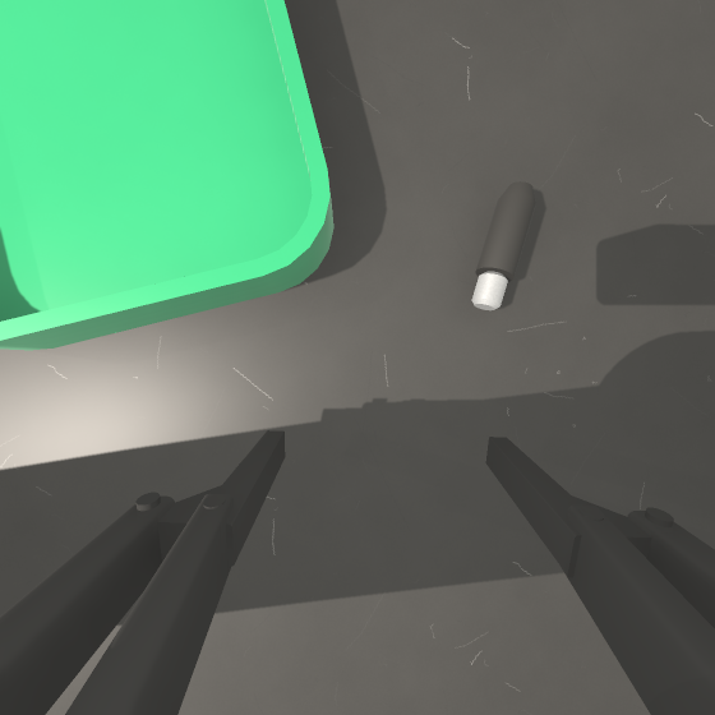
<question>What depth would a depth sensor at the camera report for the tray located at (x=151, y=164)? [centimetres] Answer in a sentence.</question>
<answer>I'd say 13.3 cm.</answer>
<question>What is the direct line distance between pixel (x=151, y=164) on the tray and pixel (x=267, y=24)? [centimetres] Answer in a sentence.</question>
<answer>That's roughly 7.9 cm.</answer>
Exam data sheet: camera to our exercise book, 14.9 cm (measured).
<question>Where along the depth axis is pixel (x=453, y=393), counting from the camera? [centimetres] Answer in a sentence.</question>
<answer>That's 13.7 cm.</answer>
